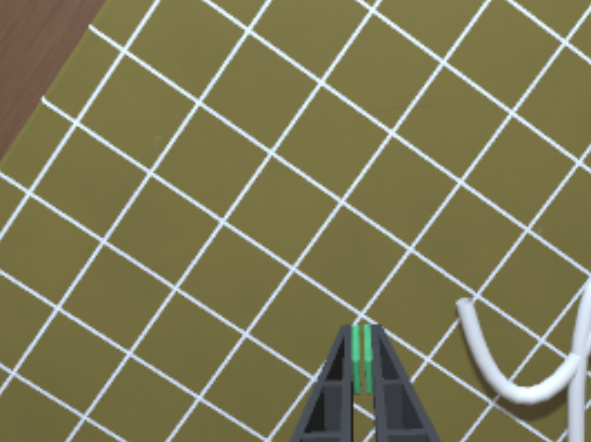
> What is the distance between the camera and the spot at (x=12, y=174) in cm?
23.8 cm
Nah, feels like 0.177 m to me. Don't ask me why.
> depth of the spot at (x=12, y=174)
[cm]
23.8 cm
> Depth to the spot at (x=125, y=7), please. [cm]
22.2 cm
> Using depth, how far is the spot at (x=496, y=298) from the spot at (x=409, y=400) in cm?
13.4 cm
